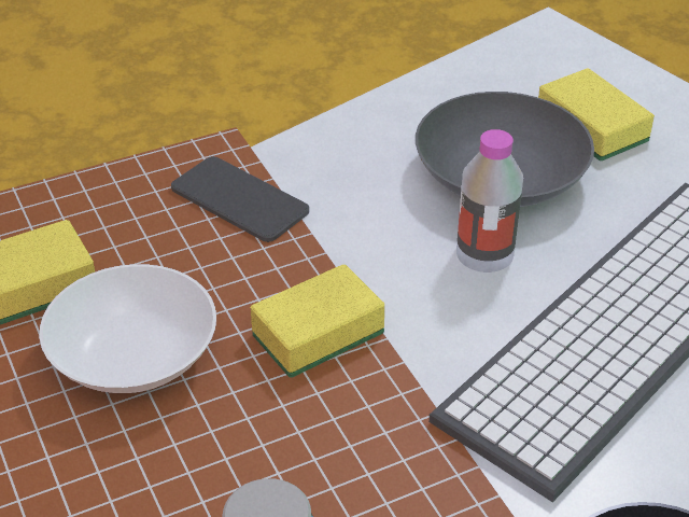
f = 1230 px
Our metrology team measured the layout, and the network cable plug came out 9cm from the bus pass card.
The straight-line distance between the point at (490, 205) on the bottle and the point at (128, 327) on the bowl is 36cm.
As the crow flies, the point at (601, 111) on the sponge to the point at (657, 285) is 26cm.
